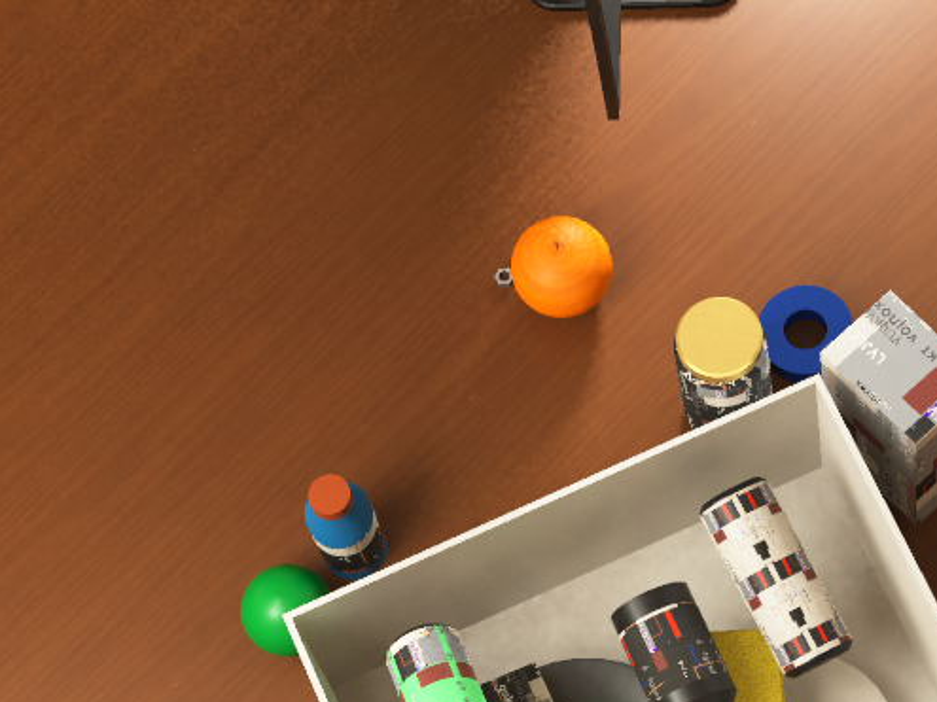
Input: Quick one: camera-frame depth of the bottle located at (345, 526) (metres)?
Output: About 2.35 m
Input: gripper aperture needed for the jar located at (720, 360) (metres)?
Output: About 0.07 m
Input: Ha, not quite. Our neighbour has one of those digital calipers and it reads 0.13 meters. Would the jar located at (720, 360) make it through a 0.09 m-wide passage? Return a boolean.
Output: False
